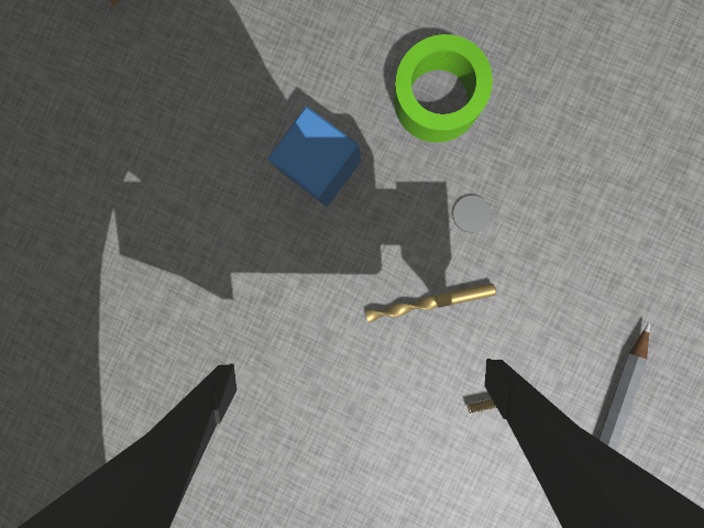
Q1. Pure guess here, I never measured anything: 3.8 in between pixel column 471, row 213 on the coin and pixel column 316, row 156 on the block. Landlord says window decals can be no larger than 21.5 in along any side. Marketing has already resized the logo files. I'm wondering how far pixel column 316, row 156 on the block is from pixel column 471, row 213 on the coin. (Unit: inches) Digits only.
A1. 3.5

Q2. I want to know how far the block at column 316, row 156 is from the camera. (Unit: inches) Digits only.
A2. 6.9

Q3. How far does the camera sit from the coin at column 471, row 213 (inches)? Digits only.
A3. 7.9

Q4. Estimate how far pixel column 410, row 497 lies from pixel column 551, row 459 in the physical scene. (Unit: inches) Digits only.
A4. 5

